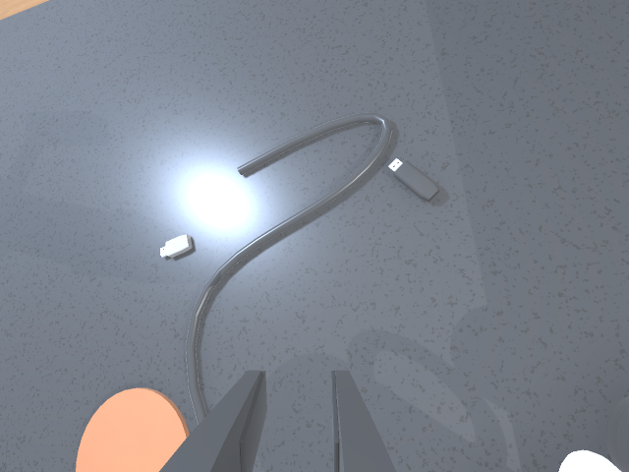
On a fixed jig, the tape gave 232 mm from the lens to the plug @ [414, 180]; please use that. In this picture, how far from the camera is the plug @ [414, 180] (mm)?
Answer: 232 mm
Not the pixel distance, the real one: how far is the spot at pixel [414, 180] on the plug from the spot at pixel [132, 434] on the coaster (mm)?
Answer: Around 267 mm
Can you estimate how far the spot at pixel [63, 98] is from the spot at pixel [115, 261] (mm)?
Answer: Around 220 mm
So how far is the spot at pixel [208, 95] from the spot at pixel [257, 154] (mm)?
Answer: Around 88 mm
